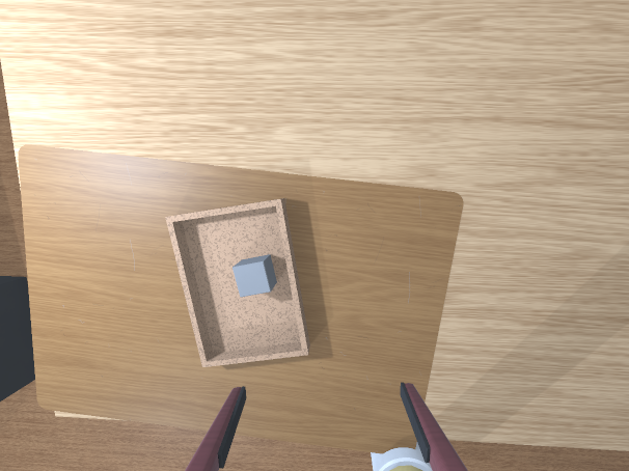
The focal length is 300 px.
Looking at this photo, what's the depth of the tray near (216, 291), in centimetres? 41.2
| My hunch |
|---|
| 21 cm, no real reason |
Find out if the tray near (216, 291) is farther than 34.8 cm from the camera yes
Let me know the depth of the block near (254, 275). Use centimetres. 36.3
